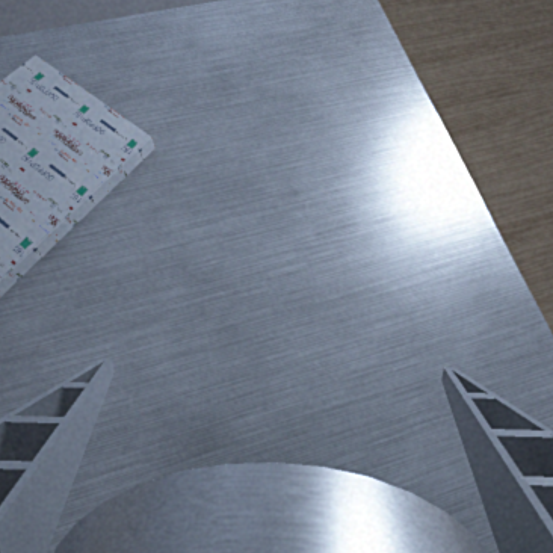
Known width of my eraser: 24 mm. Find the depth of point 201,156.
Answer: 350 mm
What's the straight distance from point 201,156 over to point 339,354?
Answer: 178 mm
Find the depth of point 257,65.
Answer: 380 mm
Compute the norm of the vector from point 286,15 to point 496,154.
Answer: 1305 mm
